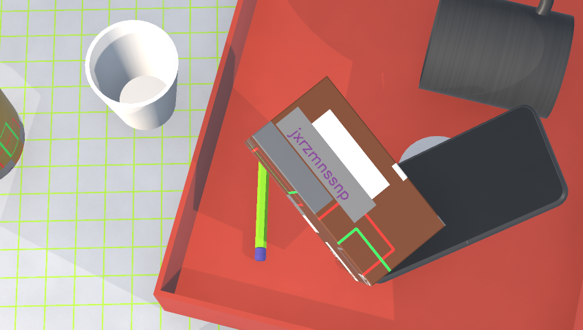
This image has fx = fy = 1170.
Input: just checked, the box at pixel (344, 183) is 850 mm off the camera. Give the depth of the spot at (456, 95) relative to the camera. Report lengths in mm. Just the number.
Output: 970
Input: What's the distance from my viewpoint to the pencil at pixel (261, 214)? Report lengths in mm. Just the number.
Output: 976
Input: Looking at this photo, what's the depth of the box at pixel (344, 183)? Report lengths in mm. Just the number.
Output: 850
